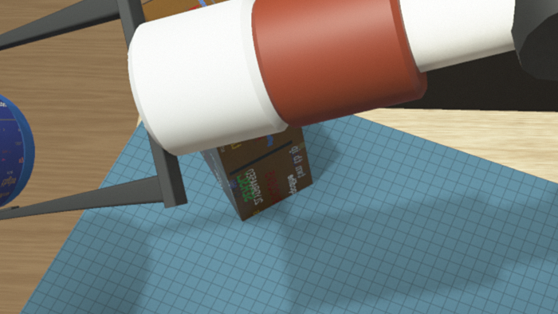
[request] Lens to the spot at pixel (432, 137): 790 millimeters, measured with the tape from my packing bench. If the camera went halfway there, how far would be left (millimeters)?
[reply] That comes to 395 millimeters.
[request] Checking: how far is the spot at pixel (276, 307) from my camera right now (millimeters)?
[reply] It's 732 millimeters away.
